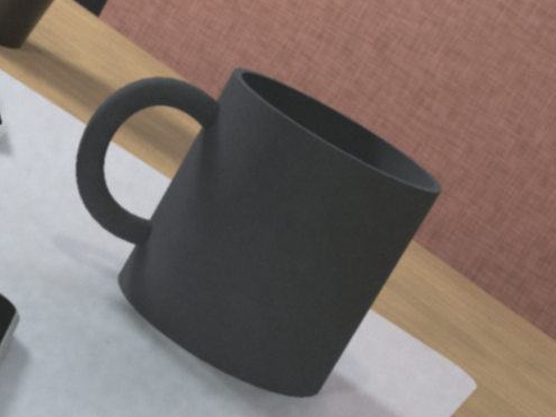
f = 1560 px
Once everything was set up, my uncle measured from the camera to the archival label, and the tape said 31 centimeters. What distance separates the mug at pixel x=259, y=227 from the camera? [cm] 51
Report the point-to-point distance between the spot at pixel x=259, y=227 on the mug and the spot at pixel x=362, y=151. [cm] 8
